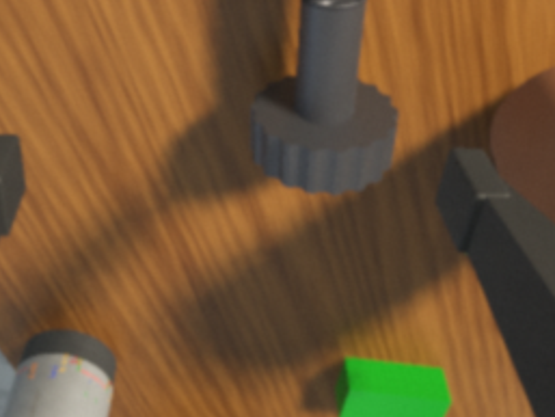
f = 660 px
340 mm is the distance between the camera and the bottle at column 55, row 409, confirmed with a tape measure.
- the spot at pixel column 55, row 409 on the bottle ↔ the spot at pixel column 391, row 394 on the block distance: 176 mm
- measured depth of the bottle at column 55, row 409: 340 mm
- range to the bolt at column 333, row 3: 209 mm
